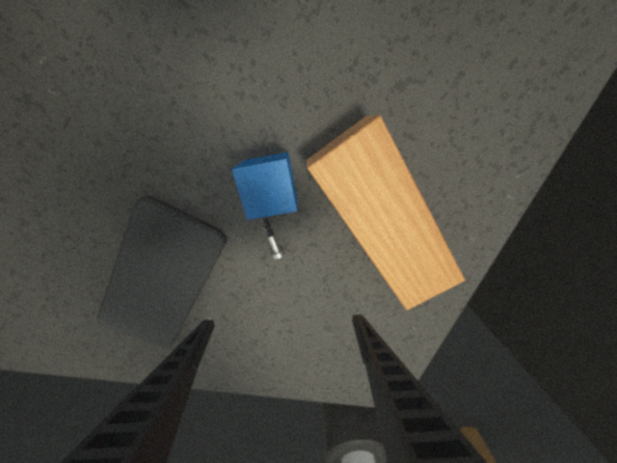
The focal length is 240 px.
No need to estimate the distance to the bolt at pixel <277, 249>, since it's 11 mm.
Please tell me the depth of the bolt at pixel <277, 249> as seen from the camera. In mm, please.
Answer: About 204 mm, going by the photo. Is 11 mm a typo?
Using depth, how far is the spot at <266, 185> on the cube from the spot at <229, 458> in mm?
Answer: Estimated: 2897 mm.
